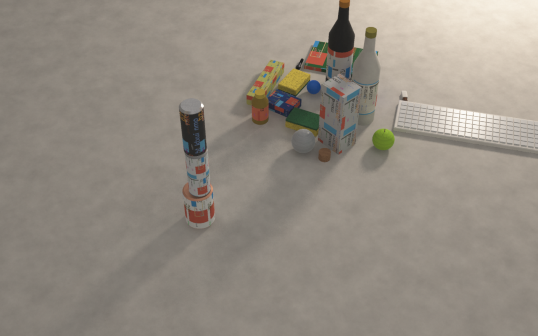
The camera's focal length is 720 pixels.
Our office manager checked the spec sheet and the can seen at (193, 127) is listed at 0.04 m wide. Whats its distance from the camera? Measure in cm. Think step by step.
Physical size = 4.0 cm (given)
Endpoints: (181, 128), (205, 126)
Size in the image = sqrt((205 - 181)**2 + (128 - 126)**2) = 24 px
Distance from the camera = focal length * physical size / size in the image = 720 * 4.0 / 24 = 120.0 cm
